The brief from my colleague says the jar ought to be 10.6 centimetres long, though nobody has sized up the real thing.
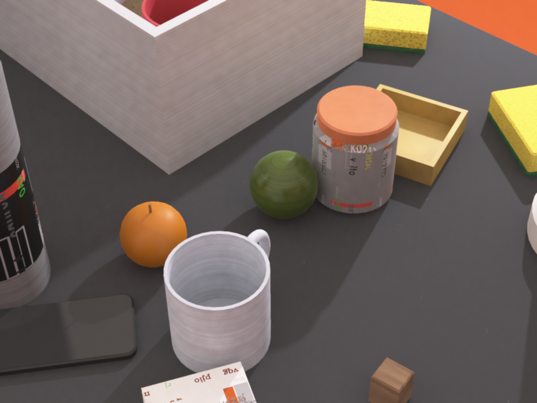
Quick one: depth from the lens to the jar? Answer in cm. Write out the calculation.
Actual span ~ 12.4 cm
Opposite edges: (346, 212), (360, 86)
Span in pixels = sqrt((360 - 346)**2 + (212 - 86)**2) = 127 px
Focal length ~ 960 px
Distance from the camera = focal length * actual span / span in pixels = 960 * 12.4 / 127 = 93.7 cm
